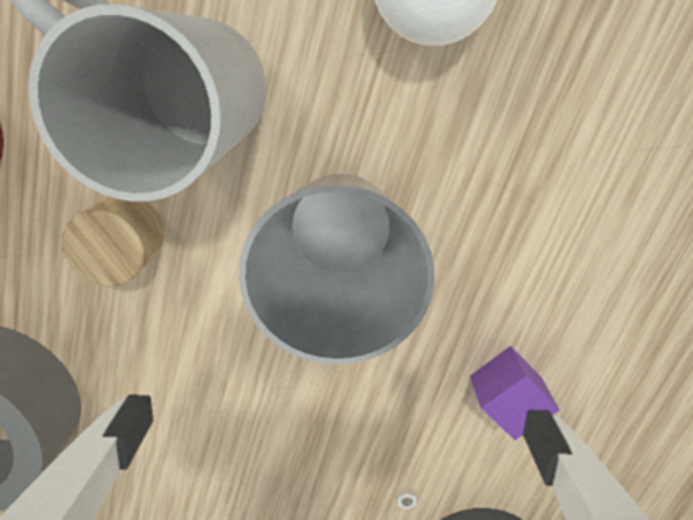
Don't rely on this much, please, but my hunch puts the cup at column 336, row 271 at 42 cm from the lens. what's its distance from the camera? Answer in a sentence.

The distance between the lens and the cup at column 336, row 271 is 31.3 cm.

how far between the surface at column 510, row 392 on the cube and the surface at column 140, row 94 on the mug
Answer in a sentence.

The 3D distance between the surface at column 510, row 392 on the cube and the surface at column 140, row 94 on the mug comes to 25.8 cm.

